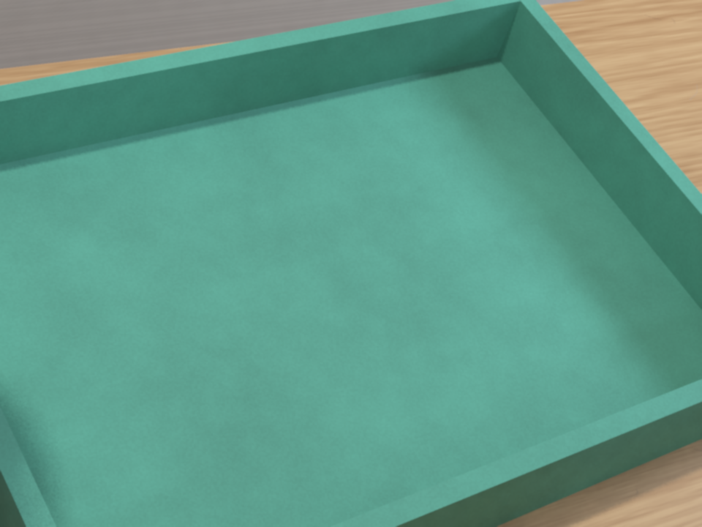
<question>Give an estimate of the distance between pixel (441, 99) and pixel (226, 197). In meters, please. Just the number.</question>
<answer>0.104</answer>
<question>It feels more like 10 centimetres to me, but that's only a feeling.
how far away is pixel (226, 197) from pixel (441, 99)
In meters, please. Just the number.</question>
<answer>0.104</answer>
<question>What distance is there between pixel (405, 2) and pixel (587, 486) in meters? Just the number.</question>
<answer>0.399</answer>
